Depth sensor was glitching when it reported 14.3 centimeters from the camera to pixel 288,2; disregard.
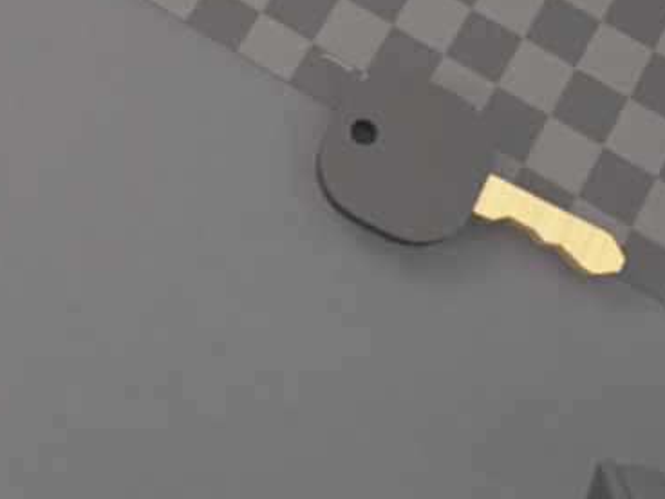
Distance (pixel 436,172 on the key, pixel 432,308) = 1.9 centimeters
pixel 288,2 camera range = 16.4 centimeters
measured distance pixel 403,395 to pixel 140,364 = 3.7 centimeters
